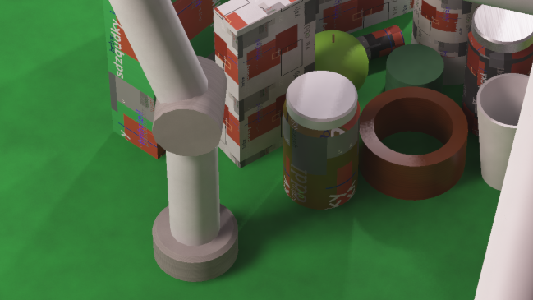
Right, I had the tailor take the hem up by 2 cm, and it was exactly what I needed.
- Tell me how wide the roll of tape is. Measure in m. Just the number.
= 0.1
